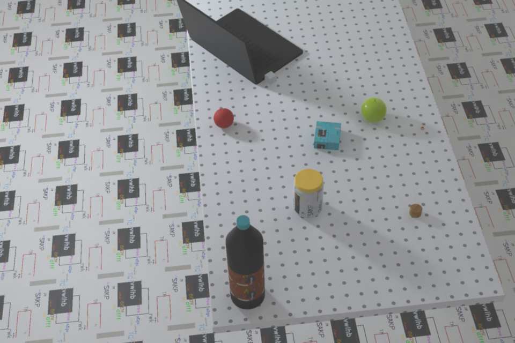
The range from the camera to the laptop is 8.1 feet.
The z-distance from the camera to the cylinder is 7.2 feet.
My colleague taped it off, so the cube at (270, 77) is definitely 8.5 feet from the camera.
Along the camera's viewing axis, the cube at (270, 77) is 8.5 feet out.
